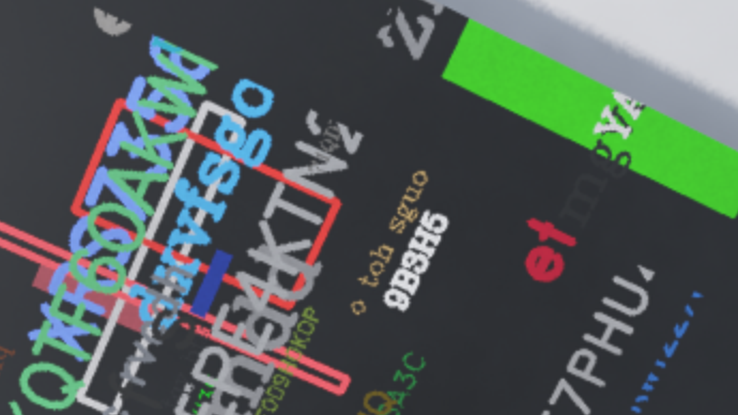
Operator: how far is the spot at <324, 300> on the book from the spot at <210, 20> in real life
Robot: 4.9 cm.
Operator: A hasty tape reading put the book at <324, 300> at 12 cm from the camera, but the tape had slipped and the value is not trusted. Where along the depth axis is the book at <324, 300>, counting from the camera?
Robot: 17.1 cm.
